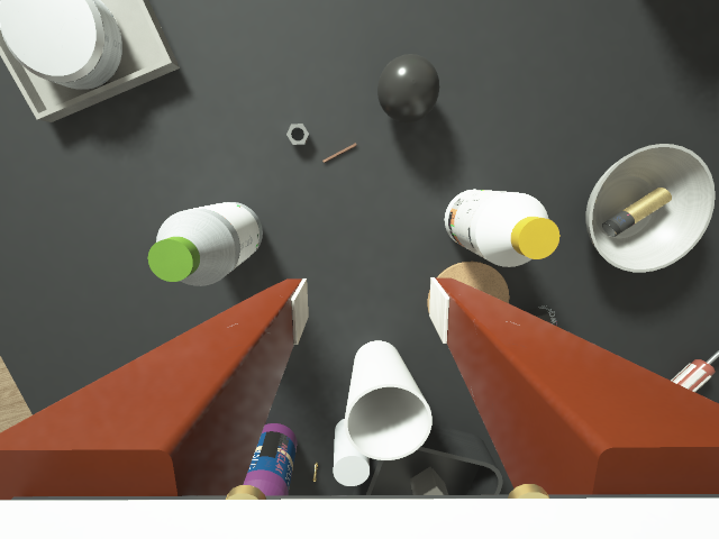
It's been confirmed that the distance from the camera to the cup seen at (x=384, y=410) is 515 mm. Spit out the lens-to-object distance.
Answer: 515 mm.
